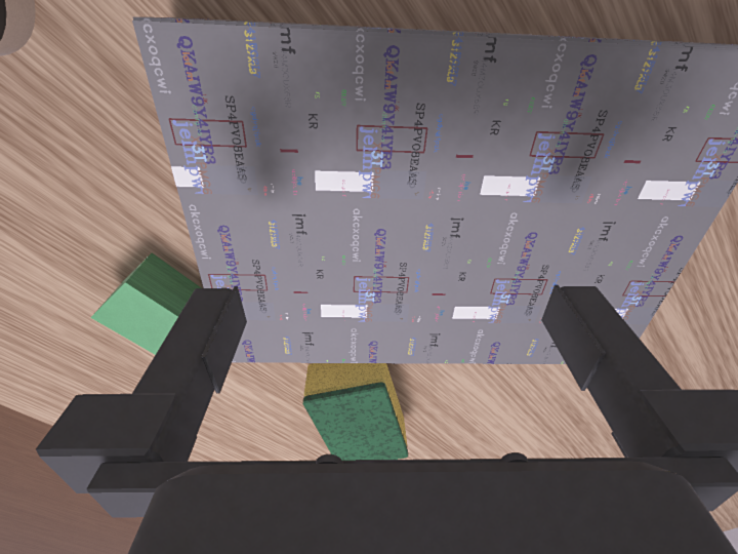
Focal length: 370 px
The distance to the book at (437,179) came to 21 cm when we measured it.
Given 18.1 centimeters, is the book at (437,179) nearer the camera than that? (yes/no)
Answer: No
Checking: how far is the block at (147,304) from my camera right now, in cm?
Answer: 26.1 centimeters
